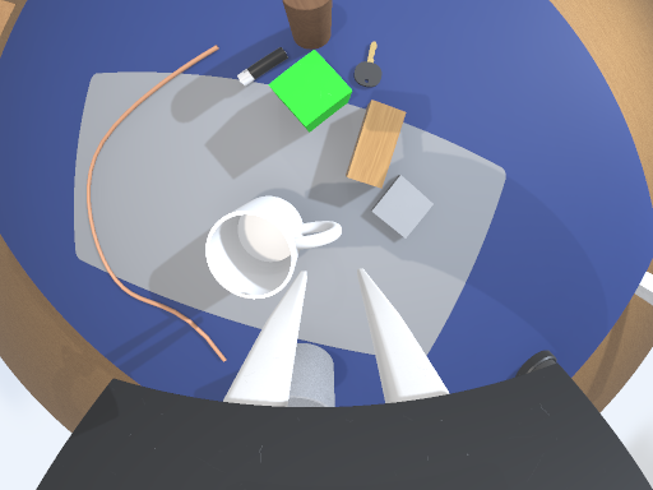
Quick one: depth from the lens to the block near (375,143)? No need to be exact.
9 in
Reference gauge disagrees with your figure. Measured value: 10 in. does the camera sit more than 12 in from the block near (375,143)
no
